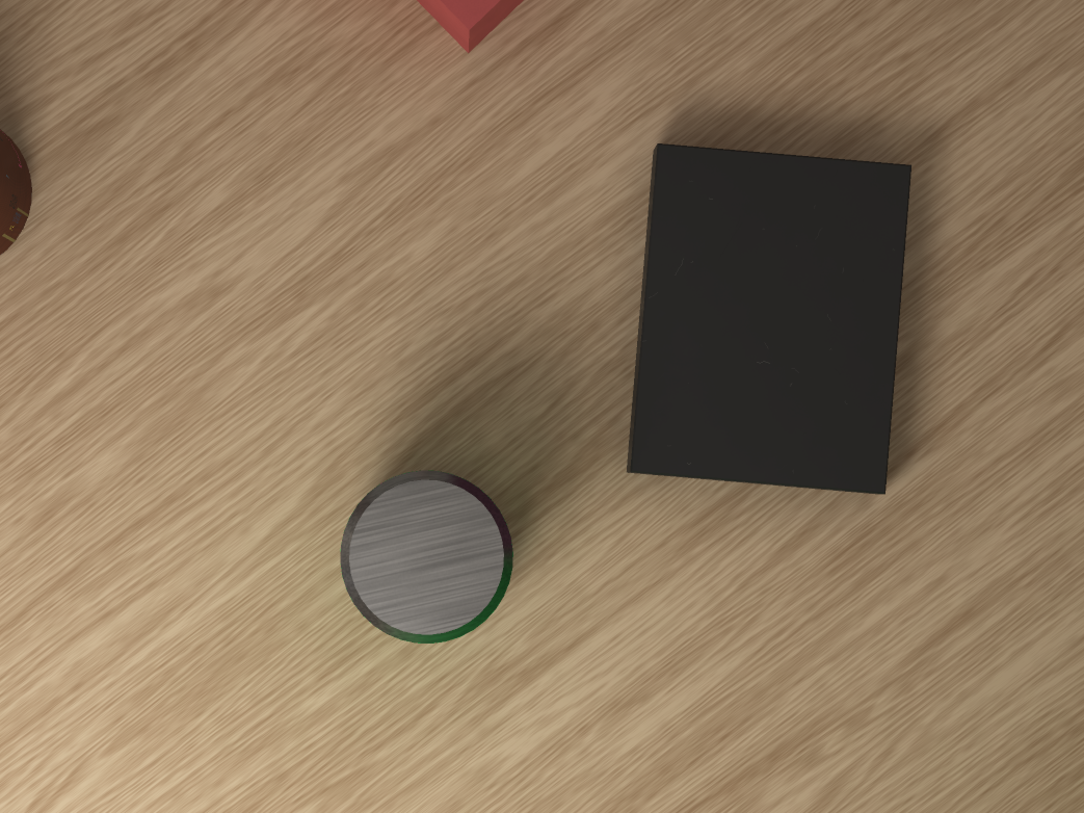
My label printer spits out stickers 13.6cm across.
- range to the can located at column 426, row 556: 107.1cm
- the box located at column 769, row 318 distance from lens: 115.8cm
